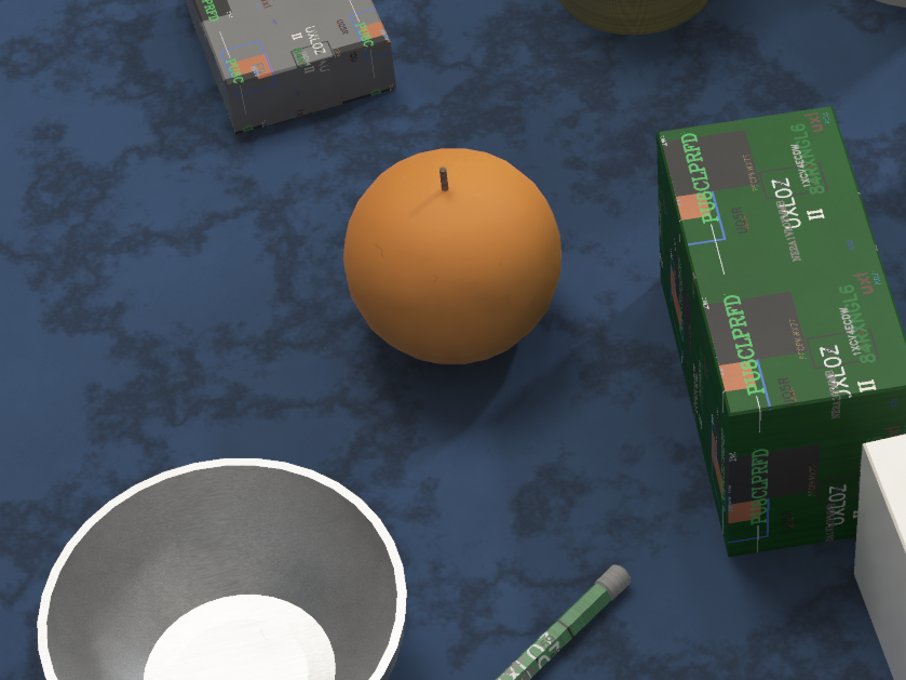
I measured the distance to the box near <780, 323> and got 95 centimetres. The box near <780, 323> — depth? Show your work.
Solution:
Distance = 95.0 cm, as given
So the depth is 95.0 cm.
